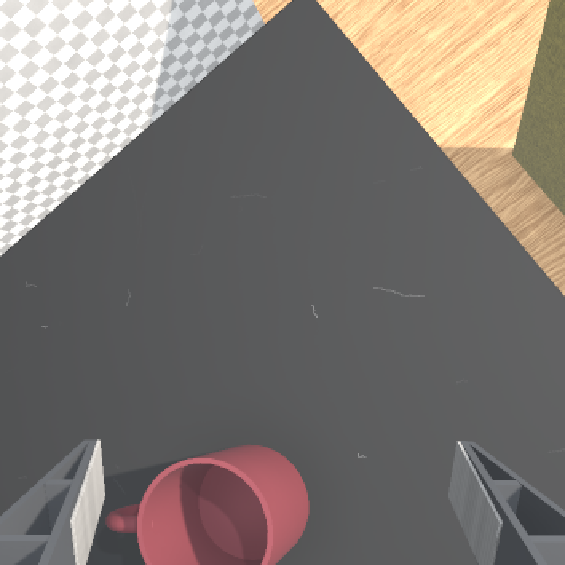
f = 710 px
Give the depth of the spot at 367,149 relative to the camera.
approx. 480 millimetres
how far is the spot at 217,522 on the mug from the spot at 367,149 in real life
approx. 268 millimetres
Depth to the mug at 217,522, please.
approx. 461 millimetres
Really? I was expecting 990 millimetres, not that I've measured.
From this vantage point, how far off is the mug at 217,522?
approx. 461 millimetres
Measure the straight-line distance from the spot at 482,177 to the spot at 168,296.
approx. 1002 millimetres
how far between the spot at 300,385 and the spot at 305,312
approx. 49 millimetres
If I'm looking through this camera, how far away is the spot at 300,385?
approx. 466 millimetres
